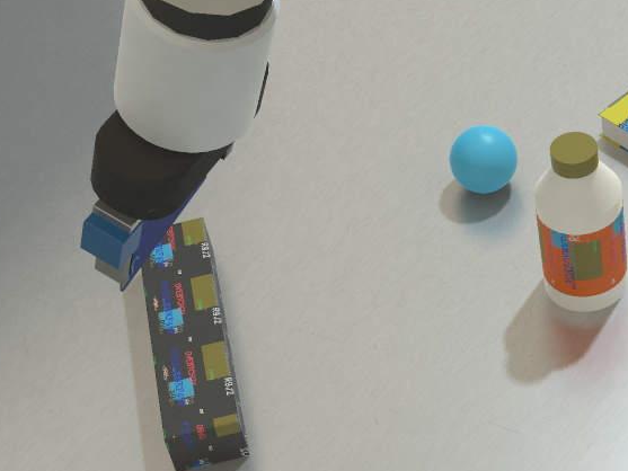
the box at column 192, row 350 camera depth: 46.5 inches
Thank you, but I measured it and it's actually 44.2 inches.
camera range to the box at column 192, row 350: 44.2 inches
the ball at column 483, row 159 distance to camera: 47 inches
